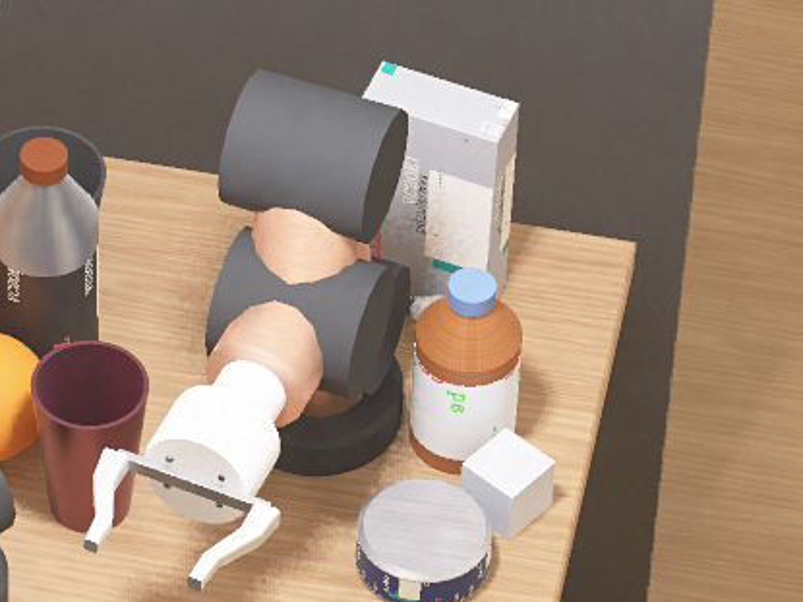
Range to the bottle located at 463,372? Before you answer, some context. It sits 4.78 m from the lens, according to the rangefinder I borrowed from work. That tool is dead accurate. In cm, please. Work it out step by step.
Depth ~ 478.0 cm (from the question)
So the depth is 478.0 cm.
